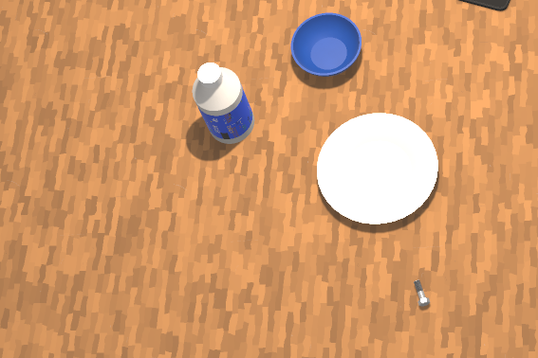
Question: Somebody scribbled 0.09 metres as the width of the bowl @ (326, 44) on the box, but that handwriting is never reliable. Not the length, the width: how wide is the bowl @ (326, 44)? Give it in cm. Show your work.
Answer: Distance ≈ 184.8 cm
Endpoints: (291, 44), (361, 44)
Size in the image = 361 - 291 = 70 px
Focal length ≈ 1360 px
Physical size = distance · size in the image / focal length = 184.8 · 70 / 1360 = 9.5 cm
